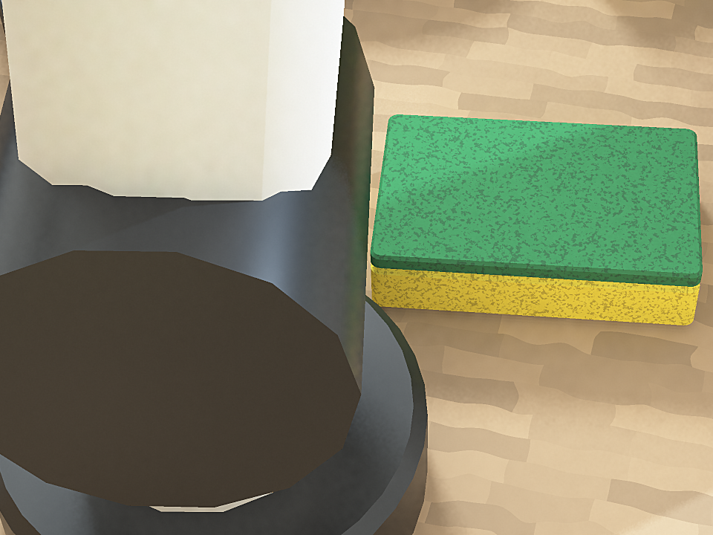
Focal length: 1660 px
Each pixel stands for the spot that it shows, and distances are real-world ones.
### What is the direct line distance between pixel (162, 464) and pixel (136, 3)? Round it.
13 centimeters

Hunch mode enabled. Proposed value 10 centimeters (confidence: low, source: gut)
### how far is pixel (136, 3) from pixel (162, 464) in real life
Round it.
13 centimeters

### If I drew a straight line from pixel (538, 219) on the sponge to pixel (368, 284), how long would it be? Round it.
6 centimeters

